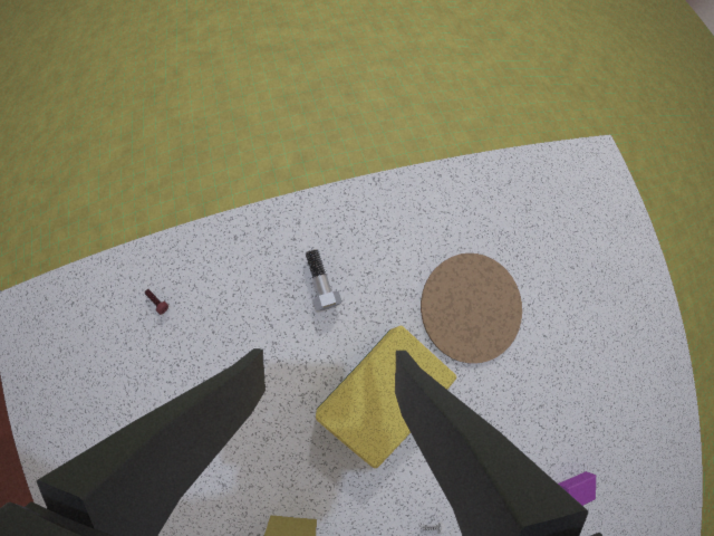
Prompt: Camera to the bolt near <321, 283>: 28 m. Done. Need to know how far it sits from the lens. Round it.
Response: I think there's been a mix-up: it looks like 28 cm, not 28 m.

